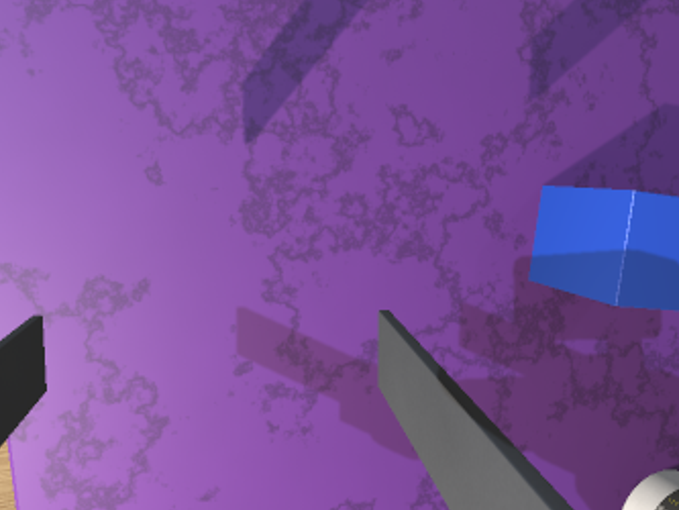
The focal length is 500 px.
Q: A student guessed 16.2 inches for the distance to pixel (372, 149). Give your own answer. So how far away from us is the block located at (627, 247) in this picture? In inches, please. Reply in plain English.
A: Relative to the camera, the block located at (627, 247) sits at a depth of 10.3 inches.
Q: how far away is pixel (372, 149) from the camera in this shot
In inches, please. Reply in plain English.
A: The scene depth at pixel (372, 149) is 10.3 inches.
